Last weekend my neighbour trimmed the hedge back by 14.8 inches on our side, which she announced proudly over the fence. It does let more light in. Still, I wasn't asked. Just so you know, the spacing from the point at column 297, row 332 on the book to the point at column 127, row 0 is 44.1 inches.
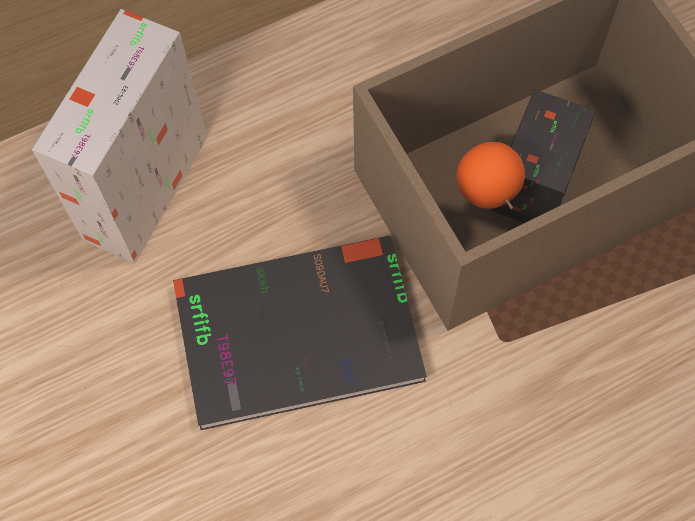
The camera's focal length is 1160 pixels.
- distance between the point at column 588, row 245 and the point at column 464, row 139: 5.5 inches
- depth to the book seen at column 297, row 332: 33.7 inches
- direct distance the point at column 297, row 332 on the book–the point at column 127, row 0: 44.1 inches
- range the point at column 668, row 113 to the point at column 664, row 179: 3.8 inches
